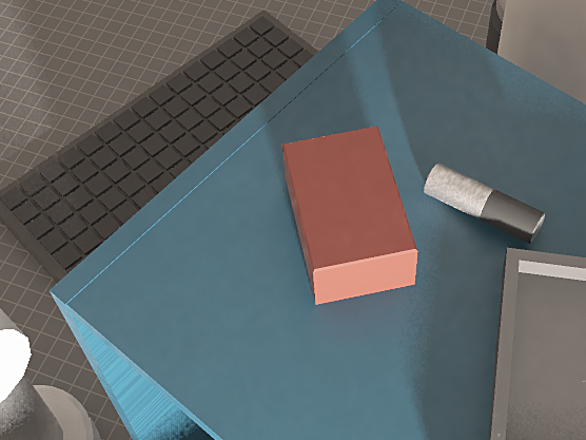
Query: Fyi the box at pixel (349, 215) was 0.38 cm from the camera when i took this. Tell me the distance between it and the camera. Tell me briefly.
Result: 0.38 cm can't be right. It looks like about 0.382 metres.
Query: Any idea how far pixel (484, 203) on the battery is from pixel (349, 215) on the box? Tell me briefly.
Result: My estimate is 0.059 metres.
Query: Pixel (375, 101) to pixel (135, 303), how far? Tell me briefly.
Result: Roughly 0.146 metres in a straight line.
